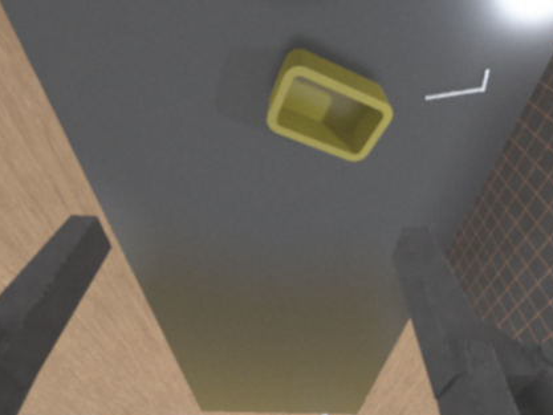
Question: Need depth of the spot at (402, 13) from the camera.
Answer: 27.5 centimeters

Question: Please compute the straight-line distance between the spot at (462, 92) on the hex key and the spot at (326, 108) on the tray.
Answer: 13.7 centimeters

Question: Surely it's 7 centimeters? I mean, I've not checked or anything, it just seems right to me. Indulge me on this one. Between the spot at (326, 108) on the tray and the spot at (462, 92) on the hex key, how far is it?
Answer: 13.7 centimeters

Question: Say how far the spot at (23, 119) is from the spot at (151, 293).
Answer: 109.3 centimeters

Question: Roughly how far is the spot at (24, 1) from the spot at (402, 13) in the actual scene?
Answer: 33.1 centimeters

